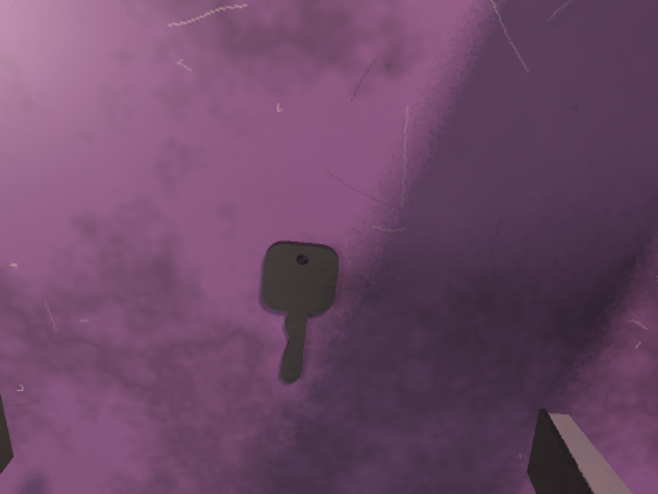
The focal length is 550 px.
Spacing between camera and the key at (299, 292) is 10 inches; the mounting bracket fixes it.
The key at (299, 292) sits 10 inches from the camera.
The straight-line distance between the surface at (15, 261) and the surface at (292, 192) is 5 inches.
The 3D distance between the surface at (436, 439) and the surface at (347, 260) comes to 4.5 inches.
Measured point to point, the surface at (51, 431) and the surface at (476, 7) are 11.1 inches apart.
